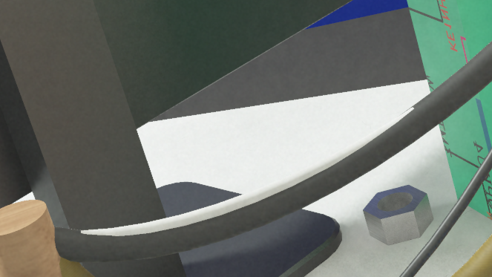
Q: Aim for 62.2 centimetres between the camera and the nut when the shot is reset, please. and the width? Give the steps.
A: Distance: about 75.8 cm
Endpoints: (367, 223), (430, 206)
Apparent size = sqrt((430 - 367)^2 + (223 - 206)^2) = 65 px
Focal length: about 1370 px
Physical size = distance * apparent size / focal length = 75.8 * 65 / 1370 = 3.6 cm
